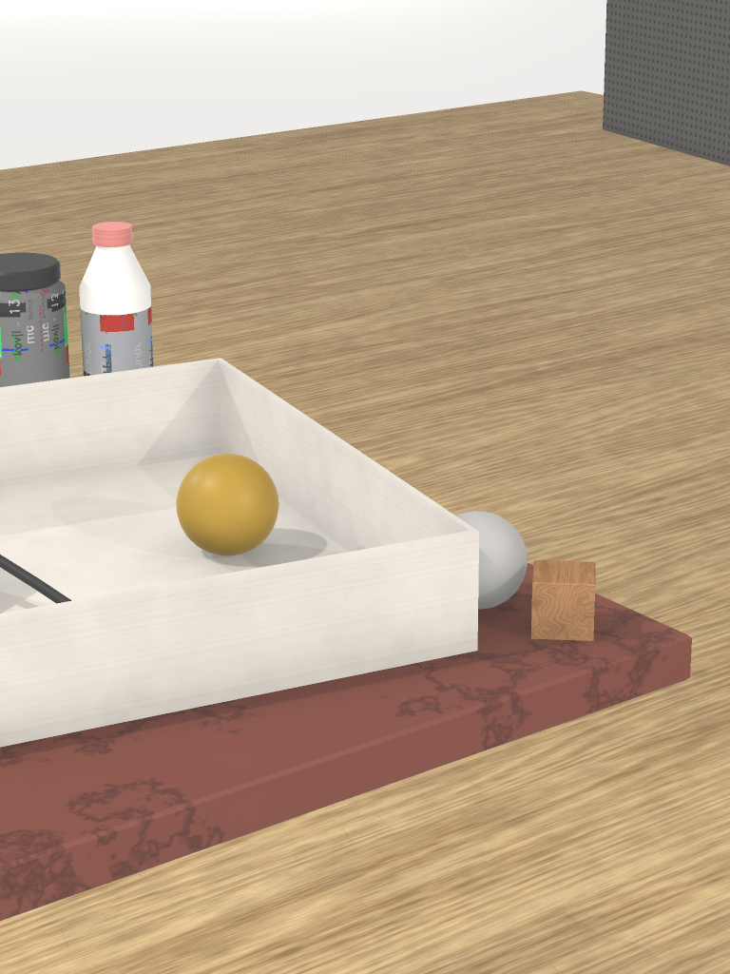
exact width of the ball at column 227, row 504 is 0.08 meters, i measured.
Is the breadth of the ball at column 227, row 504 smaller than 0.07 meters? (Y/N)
N
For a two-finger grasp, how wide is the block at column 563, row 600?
0.04 meters
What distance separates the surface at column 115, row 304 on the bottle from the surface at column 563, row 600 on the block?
0.63 meters
